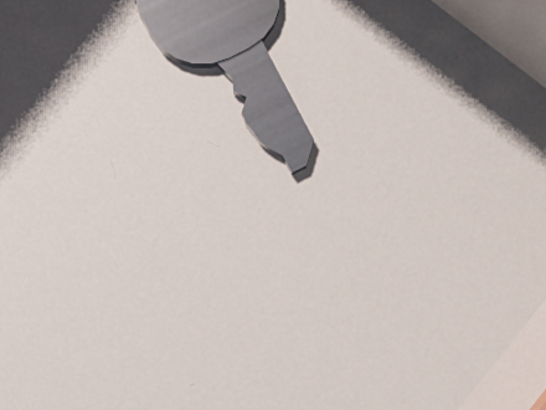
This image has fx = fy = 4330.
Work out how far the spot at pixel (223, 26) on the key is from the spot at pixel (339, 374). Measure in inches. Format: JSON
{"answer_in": 2.2}

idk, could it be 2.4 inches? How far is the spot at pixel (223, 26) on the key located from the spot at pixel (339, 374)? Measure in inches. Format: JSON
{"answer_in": 2.2}

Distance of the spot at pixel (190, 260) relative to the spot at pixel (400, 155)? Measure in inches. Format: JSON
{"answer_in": 1.4}

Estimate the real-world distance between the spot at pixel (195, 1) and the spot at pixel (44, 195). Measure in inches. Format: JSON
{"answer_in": 1.5}

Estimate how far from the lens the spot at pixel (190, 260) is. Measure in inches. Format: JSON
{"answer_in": 25.4}

